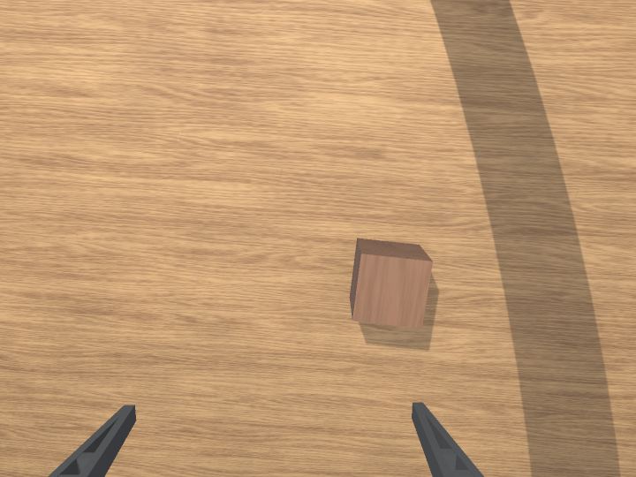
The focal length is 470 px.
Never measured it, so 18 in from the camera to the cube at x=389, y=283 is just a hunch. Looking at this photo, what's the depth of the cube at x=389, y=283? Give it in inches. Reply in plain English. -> The cube at x=389, y=283 sits about 16.5 in away.
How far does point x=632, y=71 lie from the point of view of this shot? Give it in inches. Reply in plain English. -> 17.2 in from the camera.
